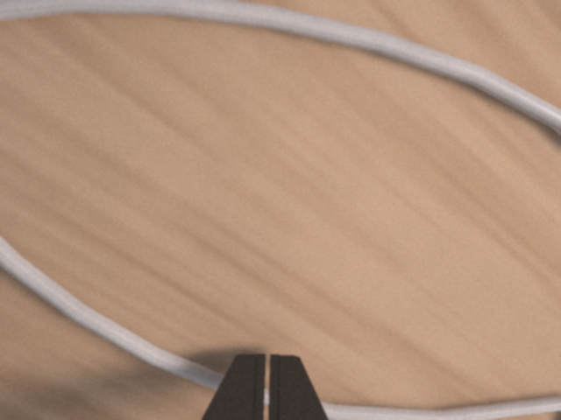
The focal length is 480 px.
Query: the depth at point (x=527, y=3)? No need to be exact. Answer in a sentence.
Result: It's roughly 4 in from the lens.
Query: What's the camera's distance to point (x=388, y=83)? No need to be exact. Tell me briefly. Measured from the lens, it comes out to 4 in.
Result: From what you told me, 4 in.
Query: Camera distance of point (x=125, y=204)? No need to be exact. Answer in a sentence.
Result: The depth is 4 in.
